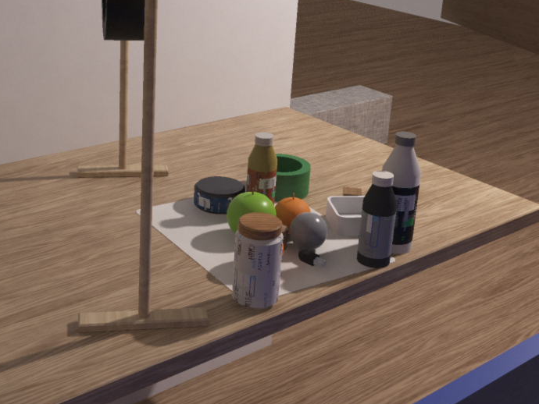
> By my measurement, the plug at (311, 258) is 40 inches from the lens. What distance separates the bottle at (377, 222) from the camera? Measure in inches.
39.6
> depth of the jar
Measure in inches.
35.2
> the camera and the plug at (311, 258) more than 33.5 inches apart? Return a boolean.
true
